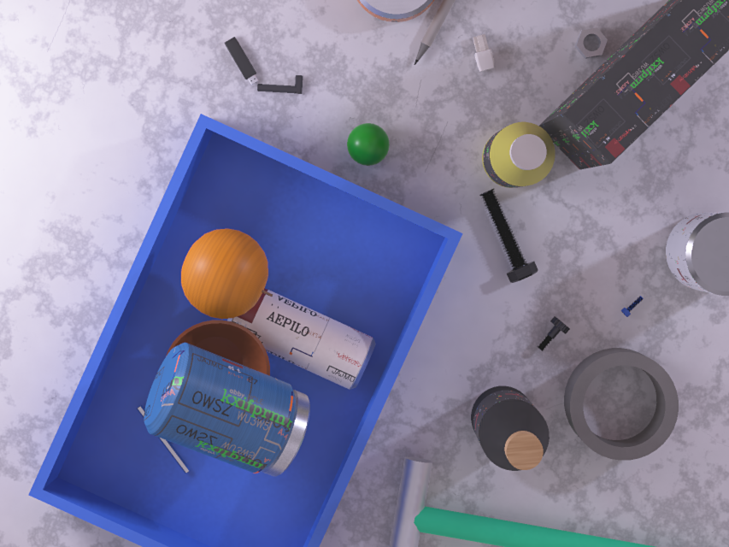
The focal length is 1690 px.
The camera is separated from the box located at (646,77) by 139 cm.
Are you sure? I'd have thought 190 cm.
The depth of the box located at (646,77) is 139 cm.
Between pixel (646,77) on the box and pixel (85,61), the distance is 54 cm.
